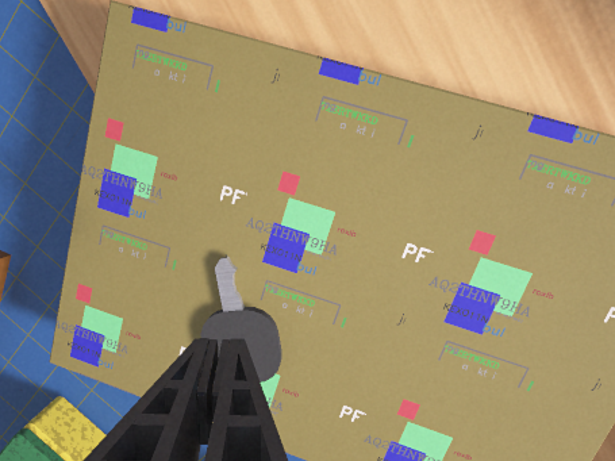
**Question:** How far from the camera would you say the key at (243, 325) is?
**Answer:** 138 mm or so.

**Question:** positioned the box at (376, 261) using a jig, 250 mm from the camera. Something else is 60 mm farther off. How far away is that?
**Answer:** That comes to 310 mm.

